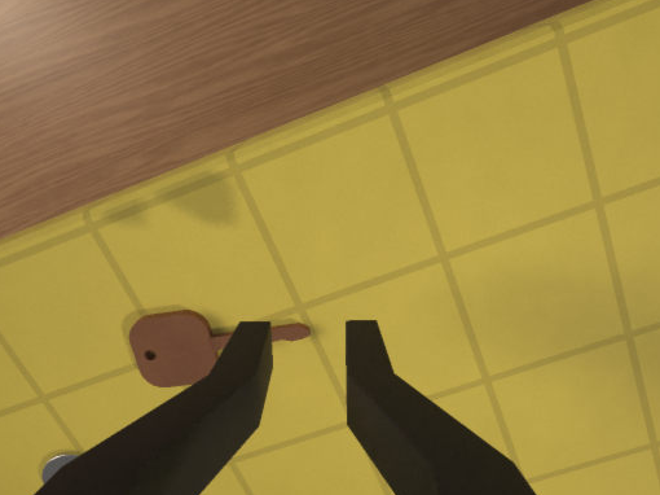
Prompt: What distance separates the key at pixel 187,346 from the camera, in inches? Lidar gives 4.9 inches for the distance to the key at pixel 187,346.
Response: 4.9

